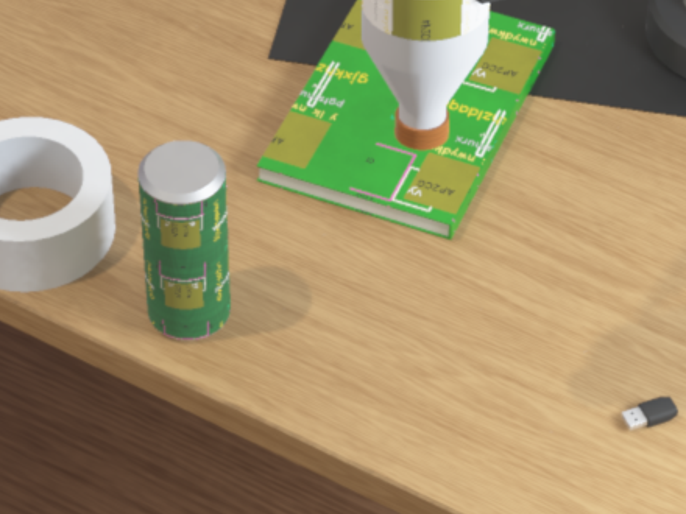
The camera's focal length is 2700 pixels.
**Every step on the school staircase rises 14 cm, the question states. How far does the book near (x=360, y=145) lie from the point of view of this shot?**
It's about 181 cm away.

